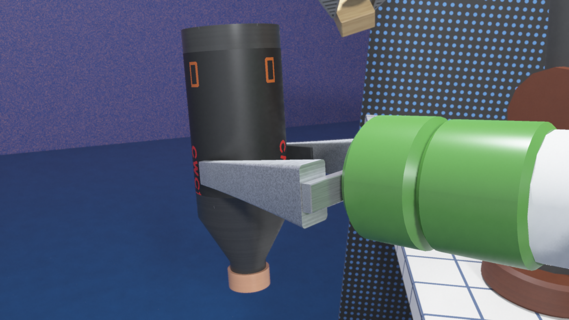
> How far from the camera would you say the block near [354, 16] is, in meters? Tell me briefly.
Close to 0.715 meters.
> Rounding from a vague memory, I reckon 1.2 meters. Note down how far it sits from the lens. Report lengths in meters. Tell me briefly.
Roughly 0.715 meters.
